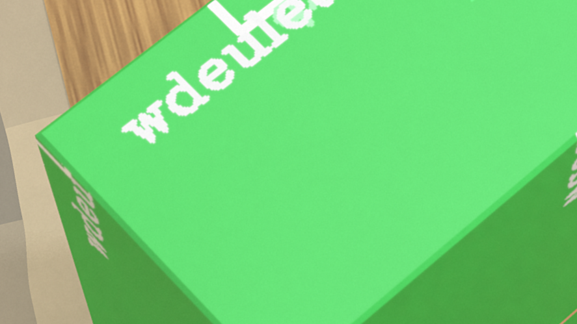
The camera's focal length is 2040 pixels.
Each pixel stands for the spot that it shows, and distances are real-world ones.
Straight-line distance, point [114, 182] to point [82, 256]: 1.7 inches.
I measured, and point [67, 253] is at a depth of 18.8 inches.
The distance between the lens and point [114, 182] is 12.1 inches.
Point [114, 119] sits 12.3 inches from the camera.
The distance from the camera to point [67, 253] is 18.8 inches.
